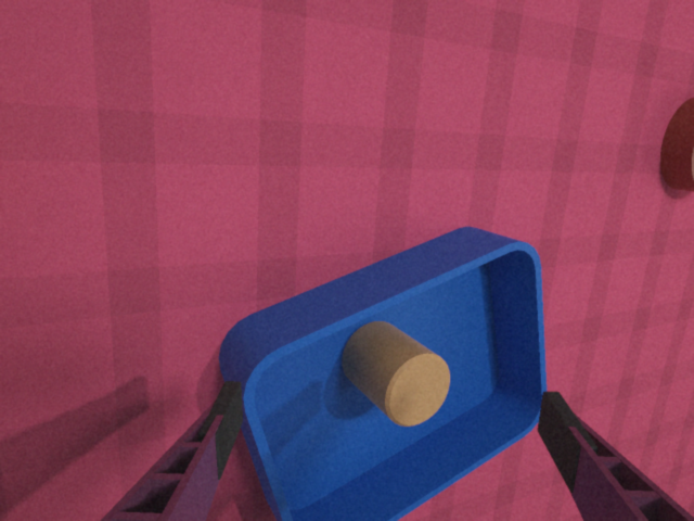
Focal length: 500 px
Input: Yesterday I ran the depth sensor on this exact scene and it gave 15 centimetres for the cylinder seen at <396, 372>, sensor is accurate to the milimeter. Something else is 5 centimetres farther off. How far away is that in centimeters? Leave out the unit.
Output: 20
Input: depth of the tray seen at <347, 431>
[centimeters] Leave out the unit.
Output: 18.5
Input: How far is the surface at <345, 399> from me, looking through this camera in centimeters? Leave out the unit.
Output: 18.1
